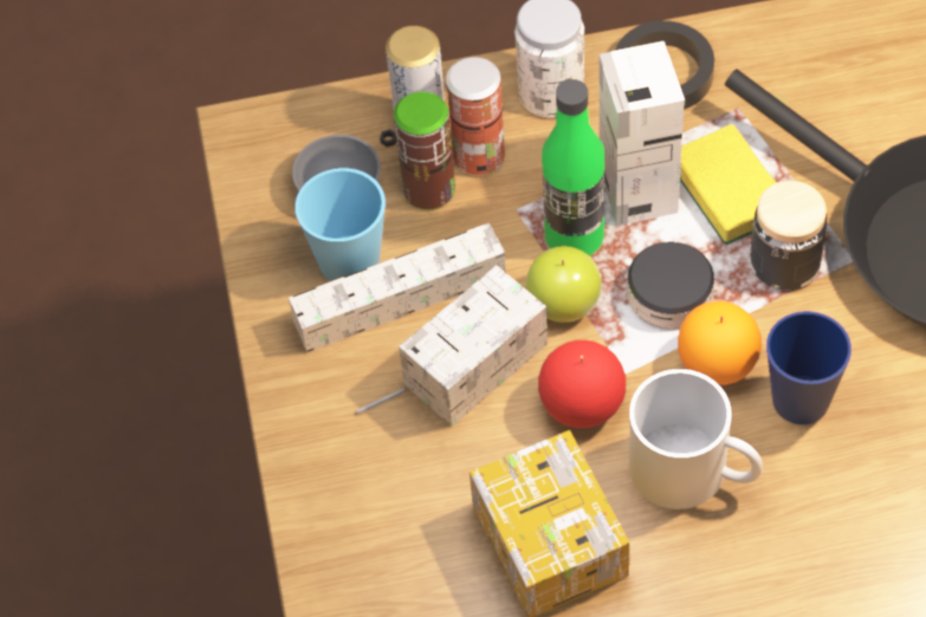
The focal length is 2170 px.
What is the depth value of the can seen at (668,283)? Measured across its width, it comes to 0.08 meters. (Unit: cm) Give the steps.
Real size ≈ 8.0 cm (from the question)
Endpoints: (627, 284), (713, 284)
Apparent size = 713 - 627 = 86 px
Depth = focal length * real size / apparent size = 2170 * 8.0 / 86 = 201.9 cm
